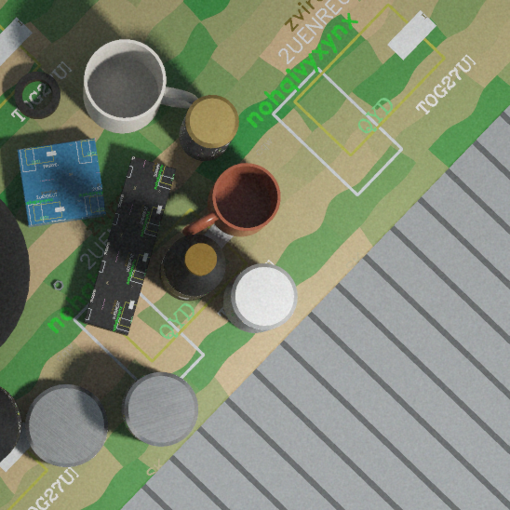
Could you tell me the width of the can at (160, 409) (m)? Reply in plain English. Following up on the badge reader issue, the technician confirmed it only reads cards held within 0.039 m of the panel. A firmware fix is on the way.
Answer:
0.07 m or so.
